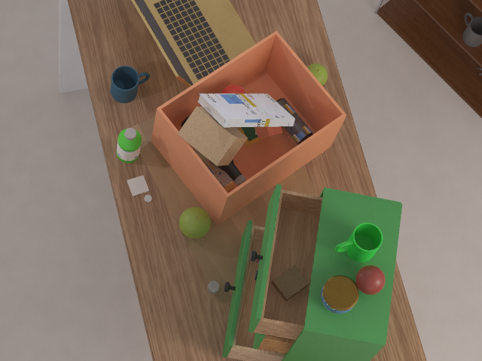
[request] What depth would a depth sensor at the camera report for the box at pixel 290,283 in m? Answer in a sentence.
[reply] The z-distance from the camera to the box at pixel 290,283 is 3.23 m.
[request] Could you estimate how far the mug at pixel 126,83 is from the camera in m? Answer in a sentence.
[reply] The z-distance from the camera to the mug at pixel 126,83 is 3.71 m.
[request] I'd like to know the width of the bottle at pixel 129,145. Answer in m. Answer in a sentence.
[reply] Measured across, the bottle at pixel 129,145 comes to 0.06 m.
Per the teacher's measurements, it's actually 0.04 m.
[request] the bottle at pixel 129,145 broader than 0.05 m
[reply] no
